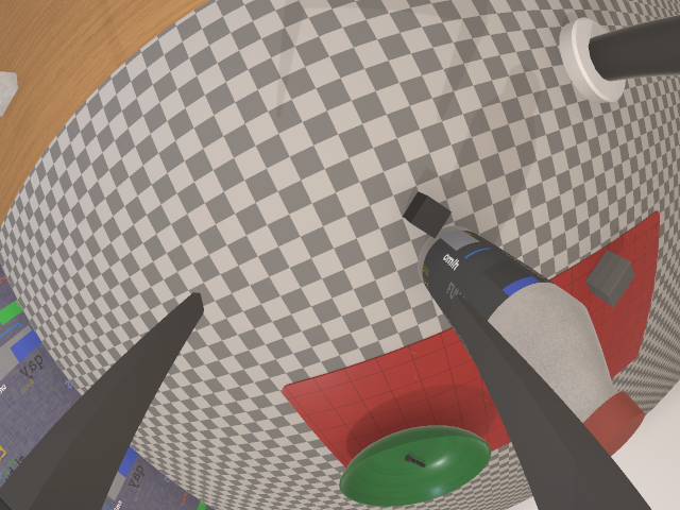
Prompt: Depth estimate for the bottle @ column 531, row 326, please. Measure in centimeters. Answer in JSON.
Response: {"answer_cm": 9.6}

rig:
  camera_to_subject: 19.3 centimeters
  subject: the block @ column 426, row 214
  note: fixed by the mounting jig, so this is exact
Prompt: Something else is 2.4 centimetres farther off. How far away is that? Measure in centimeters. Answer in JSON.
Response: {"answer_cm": 21.7}

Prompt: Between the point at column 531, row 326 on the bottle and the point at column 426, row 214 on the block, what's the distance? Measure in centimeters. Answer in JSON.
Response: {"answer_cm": 11.4}

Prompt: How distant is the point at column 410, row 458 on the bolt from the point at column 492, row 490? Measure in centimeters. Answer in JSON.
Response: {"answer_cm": 34.5}

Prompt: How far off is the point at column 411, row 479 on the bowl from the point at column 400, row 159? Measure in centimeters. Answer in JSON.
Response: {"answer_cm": 42.1}

